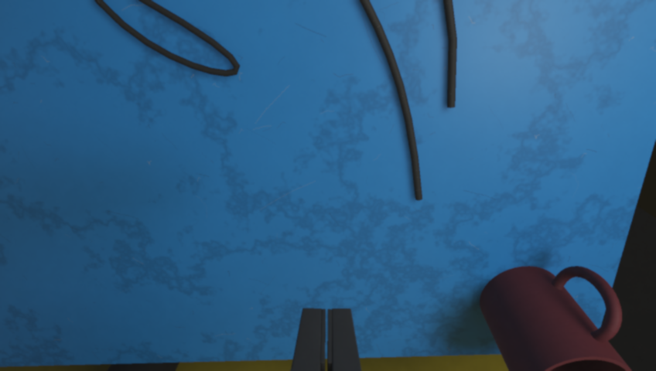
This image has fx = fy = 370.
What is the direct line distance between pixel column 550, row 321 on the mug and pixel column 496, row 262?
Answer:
approx 76 mm
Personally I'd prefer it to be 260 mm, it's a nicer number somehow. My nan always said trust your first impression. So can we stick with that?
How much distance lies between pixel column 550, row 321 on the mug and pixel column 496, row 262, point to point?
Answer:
About 76 mm, straight-line.
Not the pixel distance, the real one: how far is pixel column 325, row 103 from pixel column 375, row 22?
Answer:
74 mm
